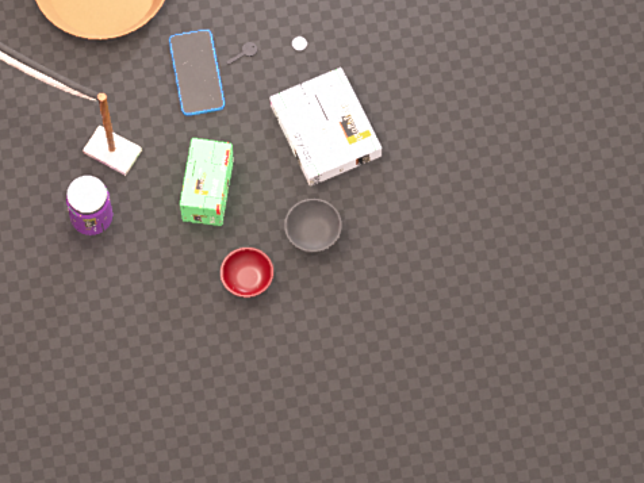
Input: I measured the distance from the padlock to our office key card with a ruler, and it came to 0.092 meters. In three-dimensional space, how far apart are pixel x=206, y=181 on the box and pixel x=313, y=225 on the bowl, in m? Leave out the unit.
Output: 0.2
